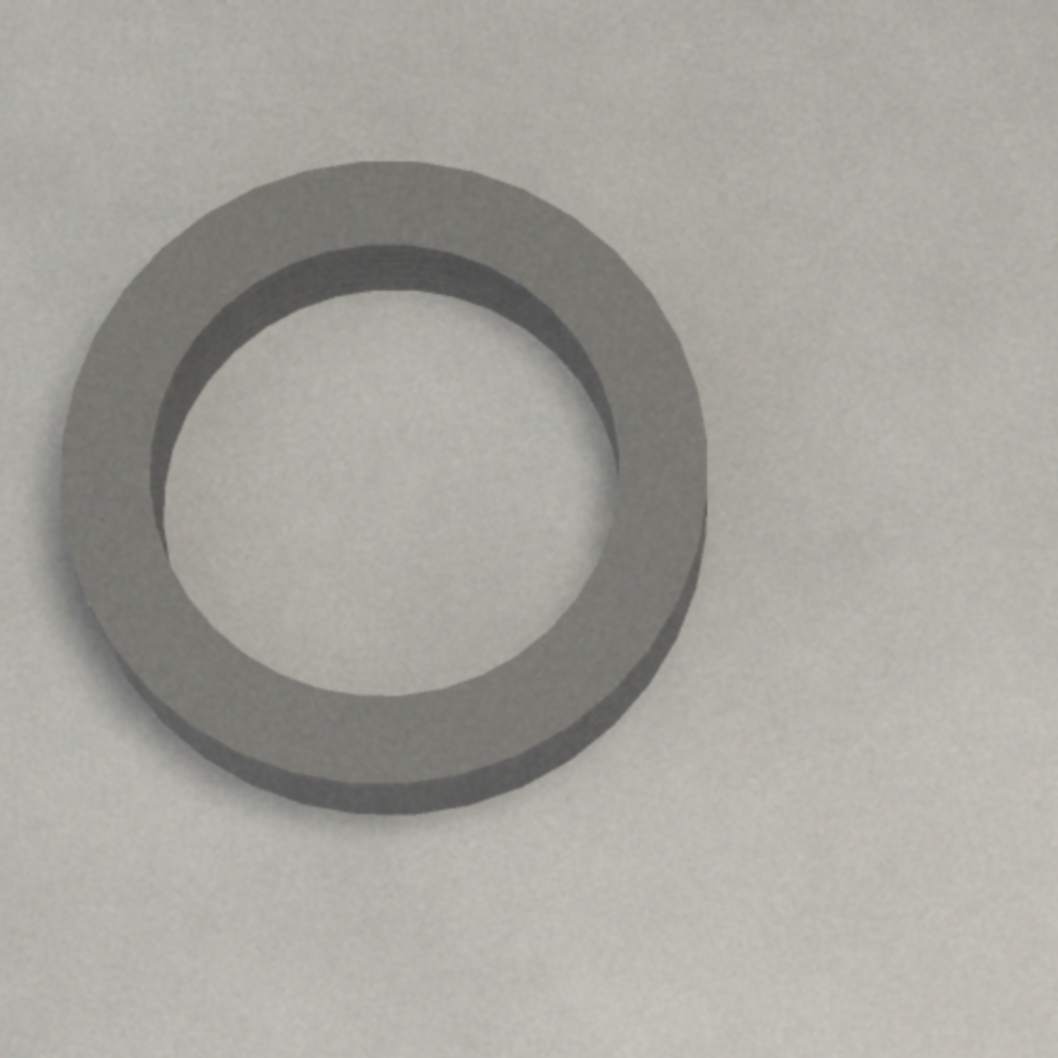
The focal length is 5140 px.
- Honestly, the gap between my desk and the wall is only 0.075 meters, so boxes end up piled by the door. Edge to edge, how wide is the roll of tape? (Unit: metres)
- 0.104 meters.
